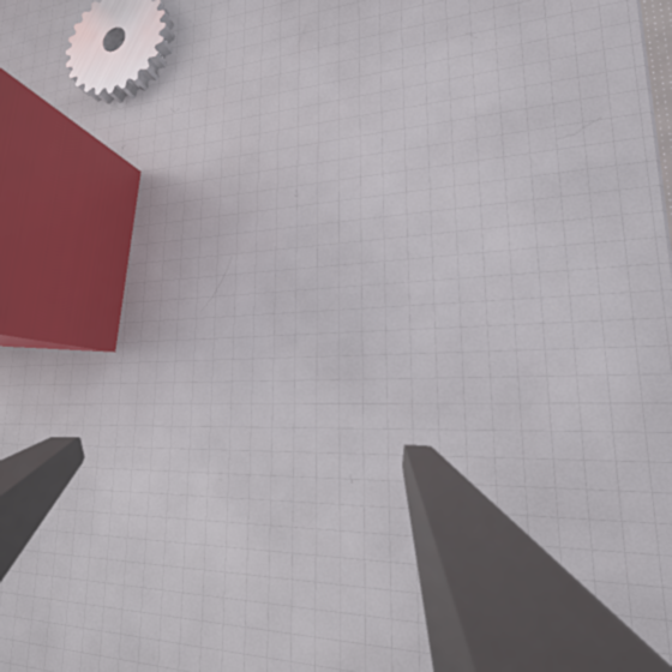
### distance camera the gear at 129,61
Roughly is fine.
8 inches

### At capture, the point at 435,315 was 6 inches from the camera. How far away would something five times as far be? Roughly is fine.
30 inches

